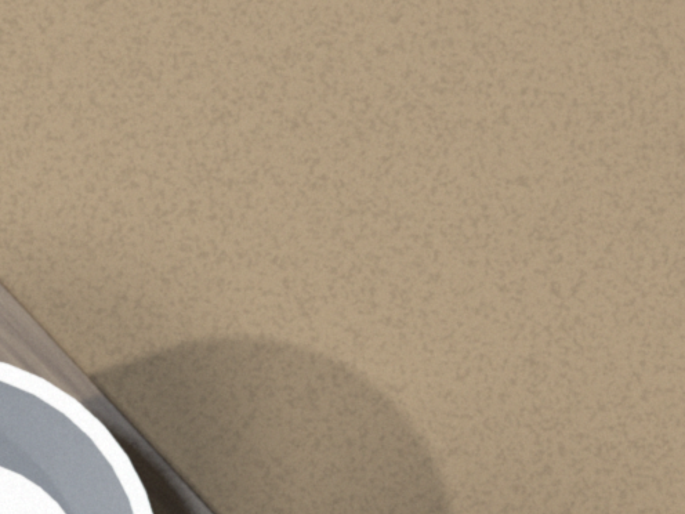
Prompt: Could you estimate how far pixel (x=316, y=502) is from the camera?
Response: About 5 feet.

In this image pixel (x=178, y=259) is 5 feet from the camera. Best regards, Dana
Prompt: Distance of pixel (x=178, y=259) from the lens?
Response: 5 feet from the camera.

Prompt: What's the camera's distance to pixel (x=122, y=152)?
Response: Depth: 5 feet.

